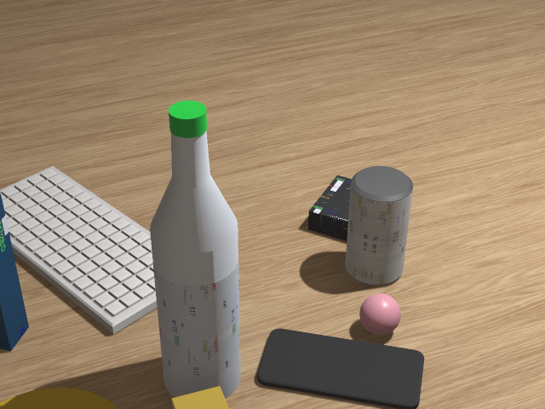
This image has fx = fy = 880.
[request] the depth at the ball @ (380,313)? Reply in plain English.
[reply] Approximately 89.2 centimetres.
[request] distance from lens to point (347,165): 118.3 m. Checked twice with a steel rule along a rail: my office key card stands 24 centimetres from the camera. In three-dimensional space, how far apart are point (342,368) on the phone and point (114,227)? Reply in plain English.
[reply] About 34 centimetres, straight-line.
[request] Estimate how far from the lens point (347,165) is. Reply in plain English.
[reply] 118.3 m can't be right. It looks like about 118.3 centimetres.
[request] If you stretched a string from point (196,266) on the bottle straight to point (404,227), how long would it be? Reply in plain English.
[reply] They're about 29.2 centimetres apart.
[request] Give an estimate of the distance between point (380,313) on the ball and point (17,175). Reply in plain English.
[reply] Roughly 54.1 centimetres.
